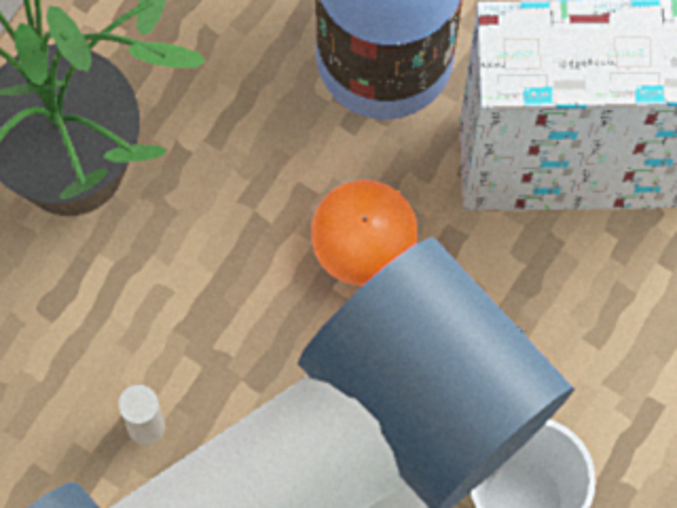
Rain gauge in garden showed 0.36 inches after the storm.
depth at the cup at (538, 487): 69.7 inches.
